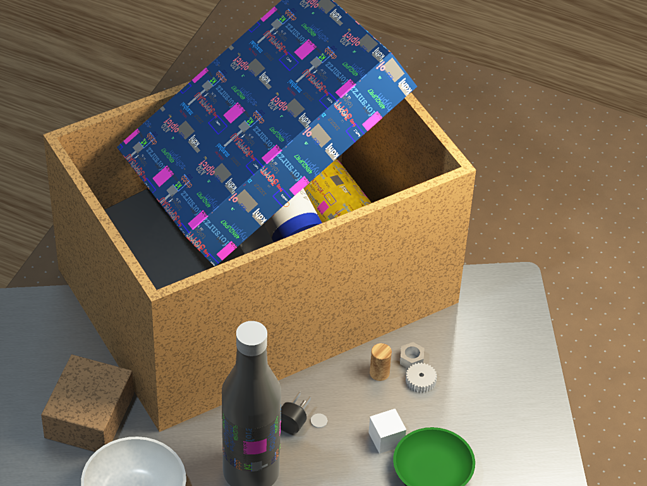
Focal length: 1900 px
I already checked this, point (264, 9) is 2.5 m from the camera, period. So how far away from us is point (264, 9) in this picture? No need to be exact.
2.5 m
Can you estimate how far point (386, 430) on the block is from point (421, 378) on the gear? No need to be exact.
0.1 m
